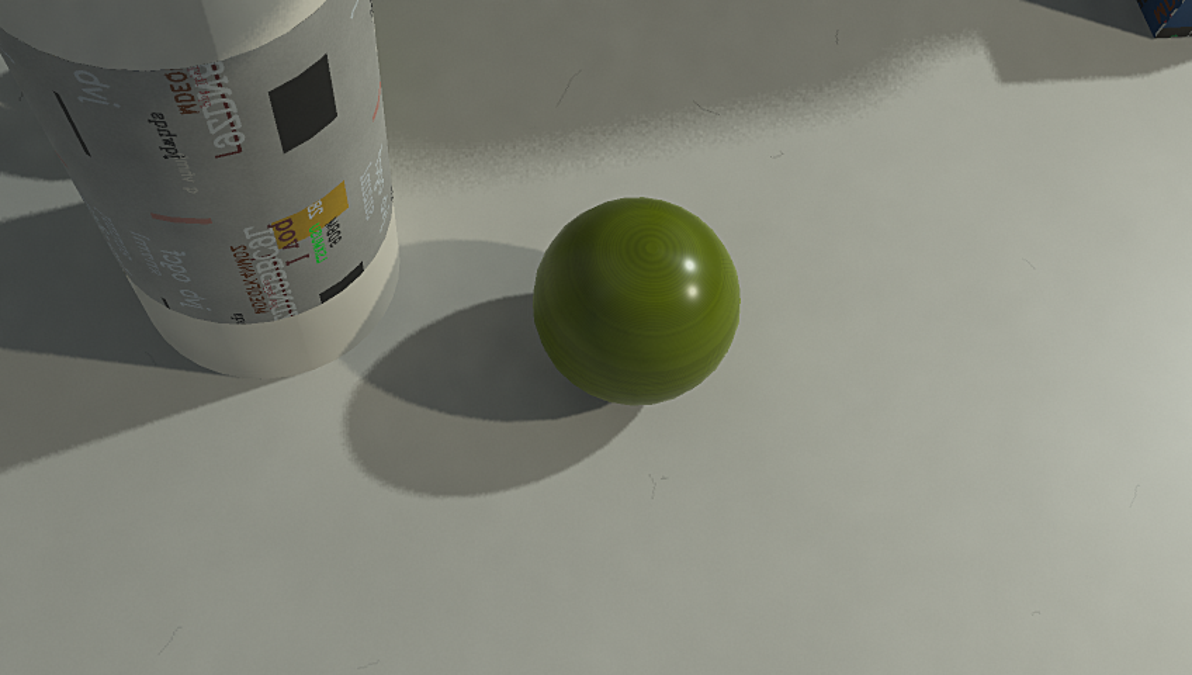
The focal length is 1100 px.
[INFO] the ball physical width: 64 mm
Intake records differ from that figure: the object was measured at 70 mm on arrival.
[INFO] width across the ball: 70 mm
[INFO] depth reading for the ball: 352 mm
